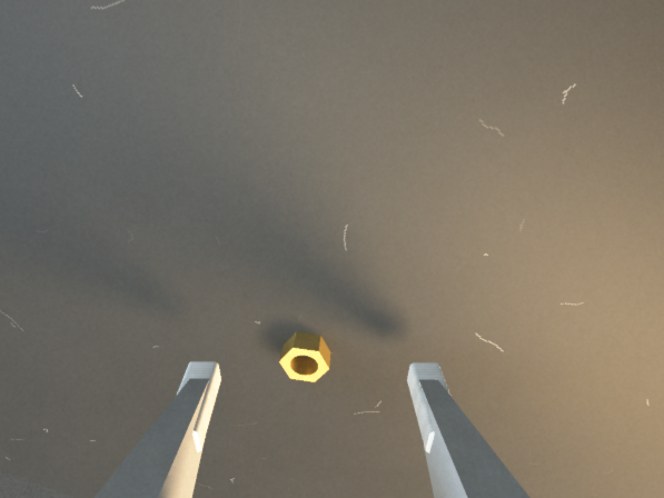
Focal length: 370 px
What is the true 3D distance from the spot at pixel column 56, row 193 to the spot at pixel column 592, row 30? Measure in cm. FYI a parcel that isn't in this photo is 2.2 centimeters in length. I'd say 15.4 centimeters.
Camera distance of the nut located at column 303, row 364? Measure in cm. The depth is 14.2 centimeters.
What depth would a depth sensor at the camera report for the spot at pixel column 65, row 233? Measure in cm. Approximately 12.3 centimeters.
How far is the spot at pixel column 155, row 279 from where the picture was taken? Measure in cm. 13 centimeters from the camera.
